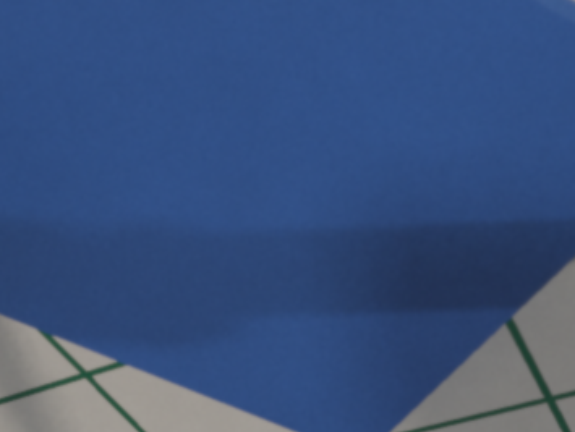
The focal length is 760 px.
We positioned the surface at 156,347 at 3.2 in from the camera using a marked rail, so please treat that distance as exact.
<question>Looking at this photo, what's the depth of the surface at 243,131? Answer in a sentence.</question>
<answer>That's 2.5 in.</answer>
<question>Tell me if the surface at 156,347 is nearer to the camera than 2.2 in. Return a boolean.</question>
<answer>False</answer>
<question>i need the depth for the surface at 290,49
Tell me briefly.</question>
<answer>2.3 in from the camera.</answer>
